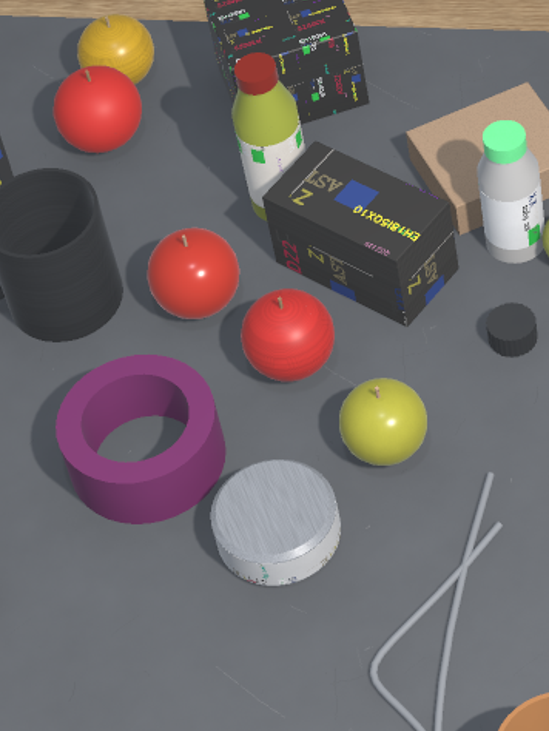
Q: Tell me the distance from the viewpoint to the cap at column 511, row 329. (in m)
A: 1.82m
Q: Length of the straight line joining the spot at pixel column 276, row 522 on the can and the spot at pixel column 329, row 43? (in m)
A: 0.41m
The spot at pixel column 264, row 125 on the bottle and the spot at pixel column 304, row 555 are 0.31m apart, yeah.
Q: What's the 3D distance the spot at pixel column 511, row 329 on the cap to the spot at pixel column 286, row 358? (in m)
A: 0.15m
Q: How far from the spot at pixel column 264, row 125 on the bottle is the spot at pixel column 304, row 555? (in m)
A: 0.31m
